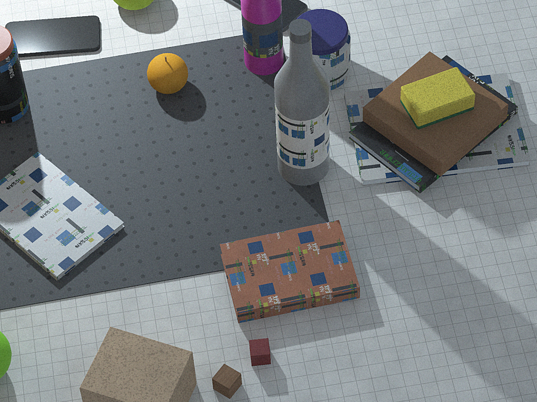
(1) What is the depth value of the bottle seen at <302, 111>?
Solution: 2.38 m.
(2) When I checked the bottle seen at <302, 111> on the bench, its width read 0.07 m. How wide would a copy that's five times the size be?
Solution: 0.35 m.
